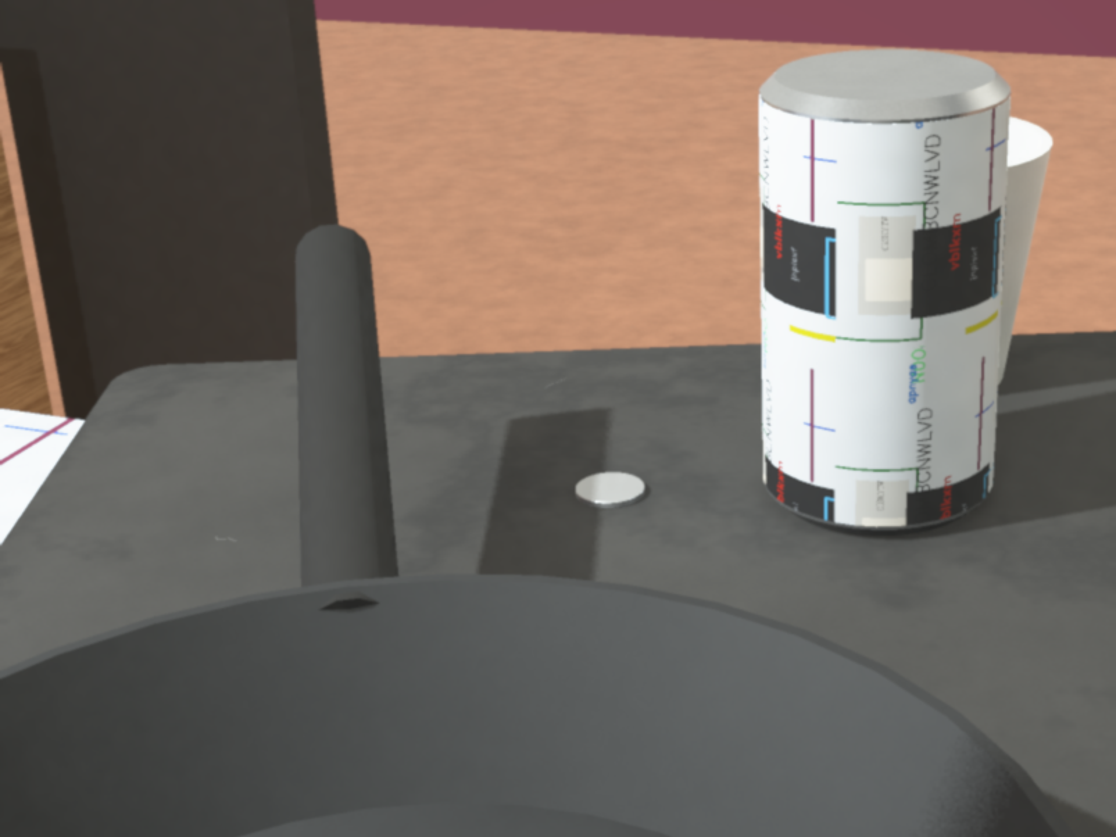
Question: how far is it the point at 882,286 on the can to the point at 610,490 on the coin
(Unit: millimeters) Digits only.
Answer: 109

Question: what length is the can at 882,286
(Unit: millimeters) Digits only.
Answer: 132

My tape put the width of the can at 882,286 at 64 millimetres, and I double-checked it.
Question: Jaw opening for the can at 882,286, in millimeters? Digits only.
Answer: 64

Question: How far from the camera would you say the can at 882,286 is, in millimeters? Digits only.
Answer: 474

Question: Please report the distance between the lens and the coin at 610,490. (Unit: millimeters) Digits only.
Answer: 536

